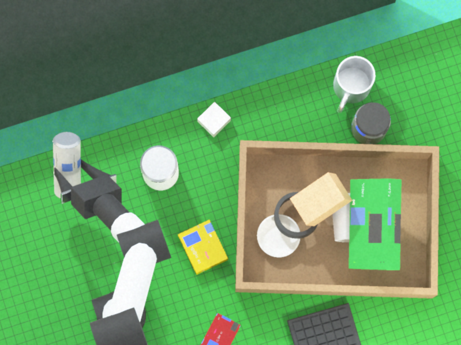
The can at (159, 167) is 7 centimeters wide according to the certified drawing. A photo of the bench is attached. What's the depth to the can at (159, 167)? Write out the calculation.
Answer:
Actual span = 7.0 cm, as given
Endpoints: (141, 170), (177, 164)
Span in pixels = sqrt((177 - 141)^2 + (170 - 164)^2) = 36 px
Focal length: about 1470 px
Depth = focal length * actual span / span in pixels = 1470 * 7.0 / 36 = 285.8 cm
